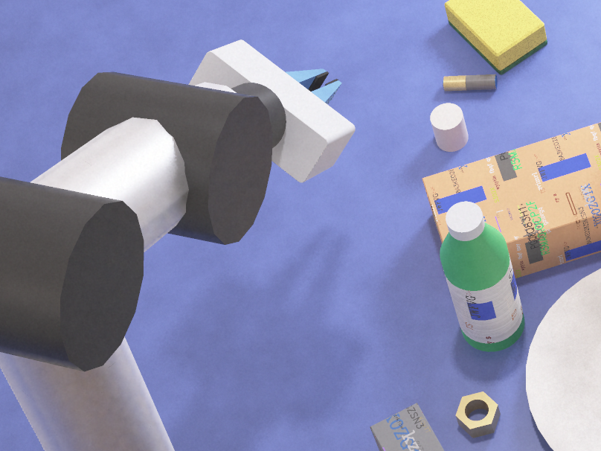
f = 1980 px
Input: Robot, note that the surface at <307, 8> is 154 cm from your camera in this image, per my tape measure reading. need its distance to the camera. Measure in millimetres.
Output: 1540
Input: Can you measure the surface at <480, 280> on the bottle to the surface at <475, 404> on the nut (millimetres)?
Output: 96
